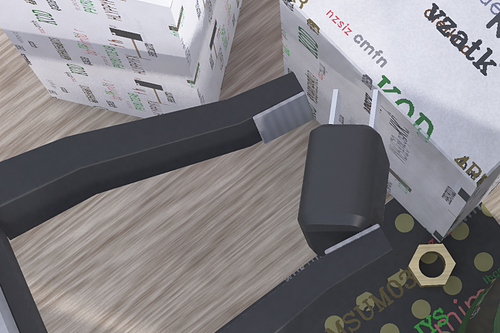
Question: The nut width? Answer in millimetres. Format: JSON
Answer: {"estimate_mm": 16}

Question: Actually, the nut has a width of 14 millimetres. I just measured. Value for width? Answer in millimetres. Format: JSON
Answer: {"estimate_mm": 14}

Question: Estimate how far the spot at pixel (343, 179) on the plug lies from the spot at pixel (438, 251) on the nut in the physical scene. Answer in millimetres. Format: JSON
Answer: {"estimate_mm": 157}

